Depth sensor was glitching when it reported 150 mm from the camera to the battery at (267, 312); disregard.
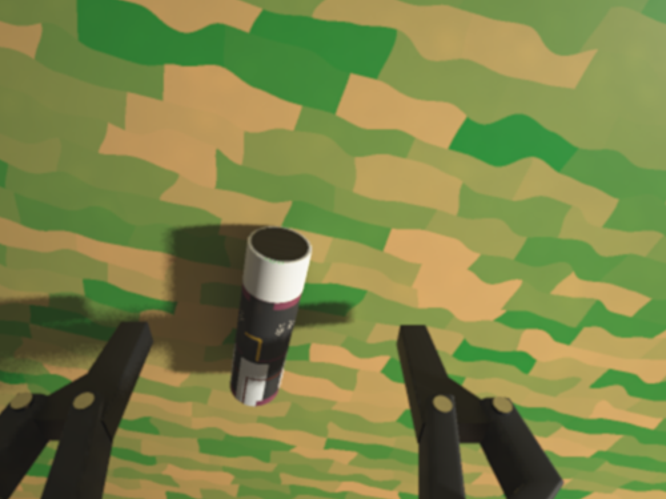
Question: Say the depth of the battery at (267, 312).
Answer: About 120 mm

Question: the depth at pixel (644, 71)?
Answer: About 102 mm

